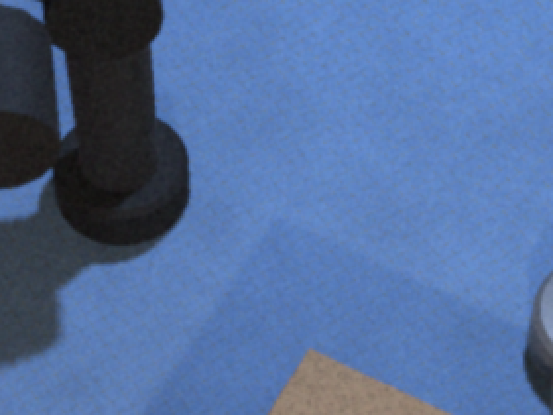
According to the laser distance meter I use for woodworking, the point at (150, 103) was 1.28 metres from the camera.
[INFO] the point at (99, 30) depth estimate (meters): 1.18
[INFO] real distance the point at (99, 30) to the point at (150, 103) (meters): 0.11
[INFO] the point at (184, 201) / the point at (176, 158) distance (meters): 0.03
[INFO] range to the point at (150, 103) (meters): 1.28
